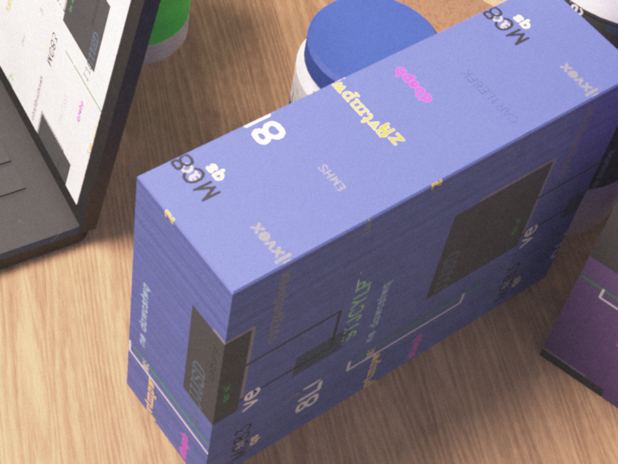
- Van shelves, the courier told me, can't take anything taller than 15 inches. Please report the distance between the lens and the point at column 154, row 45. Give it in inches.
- 29.5 inches
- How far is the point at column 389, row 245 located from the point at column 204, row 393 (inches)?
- 3.8 inches
